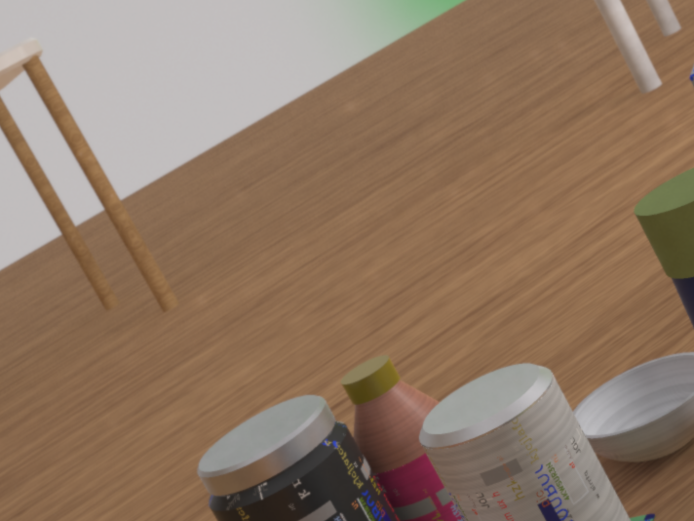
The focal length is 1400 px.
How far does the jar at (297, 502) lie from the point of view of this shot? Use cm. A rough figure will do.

70

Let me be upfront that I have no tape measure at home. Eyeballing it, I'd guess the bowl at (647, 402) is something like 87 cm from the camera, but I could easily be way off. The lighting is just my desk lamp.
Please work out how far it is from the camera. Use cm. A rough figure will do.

83

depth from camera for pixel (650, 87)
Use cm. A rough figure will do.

179

